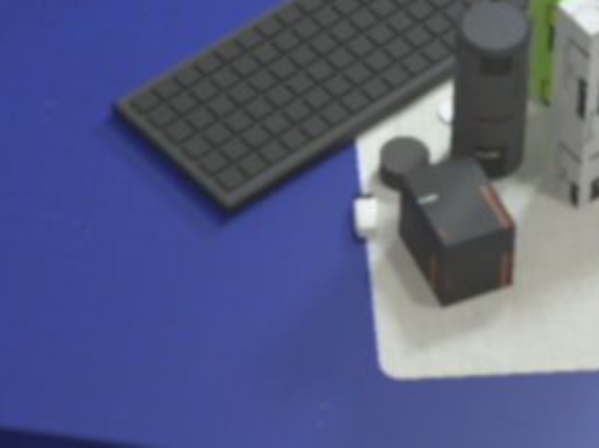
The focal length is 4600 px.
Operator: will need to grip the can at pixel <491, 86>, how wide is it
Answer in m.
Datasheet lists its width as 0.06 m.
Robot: It's 0.06 m, as stated.
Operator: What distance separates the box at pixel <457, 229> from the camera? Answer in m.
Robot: Depth: 3.7 m.
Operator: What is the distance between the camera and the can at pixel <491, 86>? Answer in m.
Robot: It's 3.75 m away.
